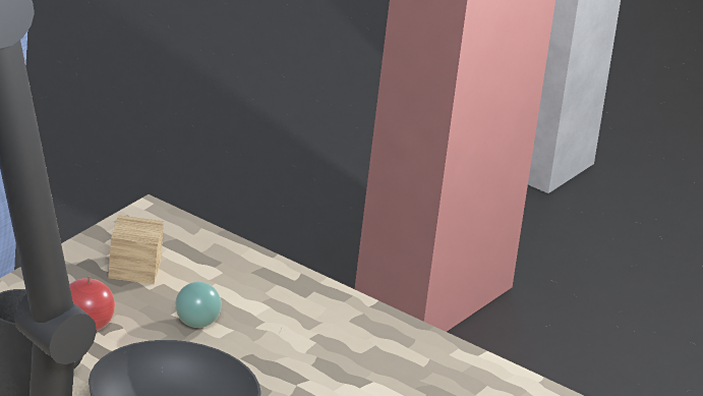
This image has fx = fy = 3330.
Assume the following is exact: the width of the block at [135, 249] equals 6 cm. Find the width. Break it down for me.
Physical size: about 6.0 cm (your figure)
No estimate is needed, so the answer is 6.0 cm.
